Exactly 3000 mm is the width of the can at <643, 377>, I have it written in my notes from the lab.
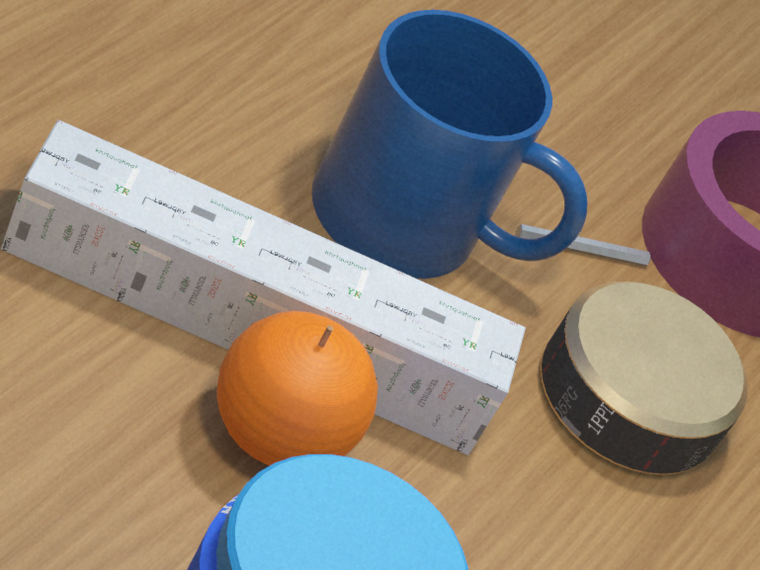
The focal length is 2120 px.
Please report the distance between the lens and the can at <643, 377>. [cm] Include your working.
3000 mm can't be right, so I'll go by the picture.
Actual size ≈ 8.3 cm
Opposite edges: (561, 323), (726, 433)
Size in pixels = √((726 - 561)² + (433 - 323)²) = 198 px
Distance = focal length × actual size / size in pixels = 2120 × 8.3 / 198 = 88.9 cm
